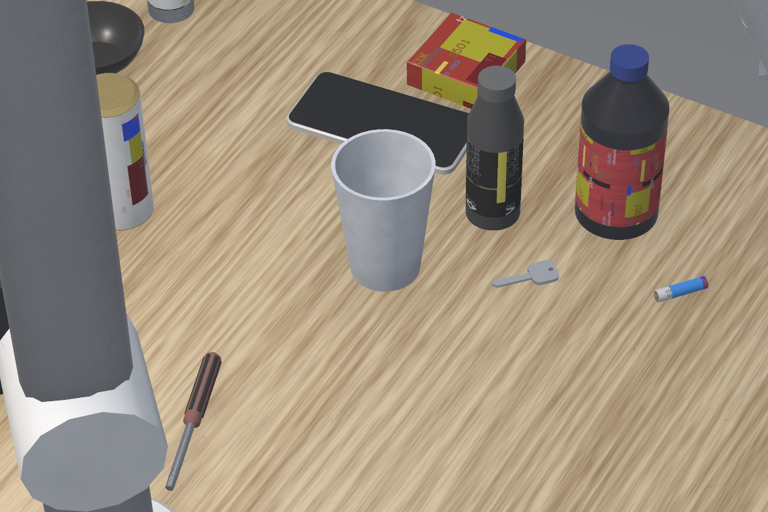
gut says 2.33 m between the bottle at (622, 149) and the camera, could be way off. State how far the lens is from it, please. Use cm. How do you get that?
Real size ≈ 6.9 cm
Edges: (579, 137), (665, 146)
Size in pixels = √((665 − 579)² + (146 − 137)²) = 86 px
Focal length ≈ 2170 px
Depth = focal length × real size / size in pixels = 2170 × 6.9 / 86 = 174.1 cm
